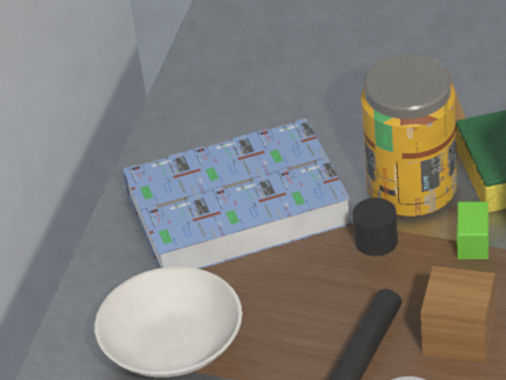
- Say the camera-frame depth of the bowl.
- 167 cm.
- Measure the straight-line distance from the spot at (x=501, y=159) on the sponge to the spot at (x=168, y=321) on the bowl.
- 36 cm.
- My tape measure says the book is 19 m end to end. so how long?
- It looks closer to 19 cm, so I'd double-check that 19 m.
